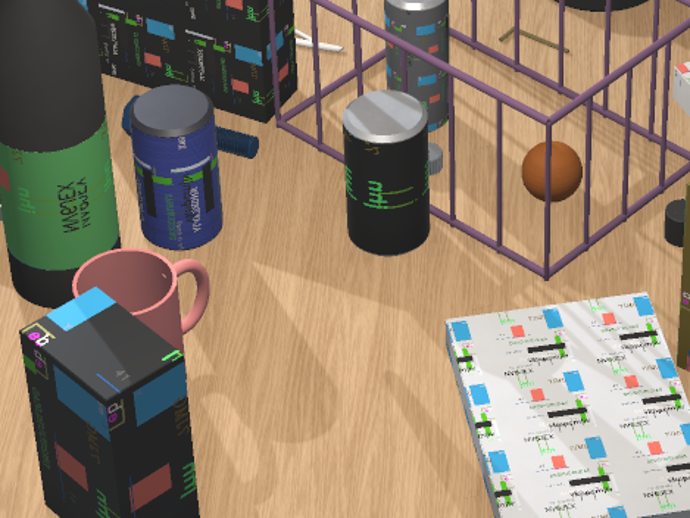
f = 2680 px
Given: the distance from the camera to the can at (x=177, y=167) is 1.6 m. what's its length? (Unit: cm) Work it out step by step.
Distance from the camera = 160.0 cm (your figure)
Opposite edges: (169, 85), (183, 249)
Size in pixels = √((183 - 169)² + (249 - 85)²) = 165 px
Physical size = distance from the camera × size in pixels / focal length = 160.0 × 165 / 2680 = 9.9 cm
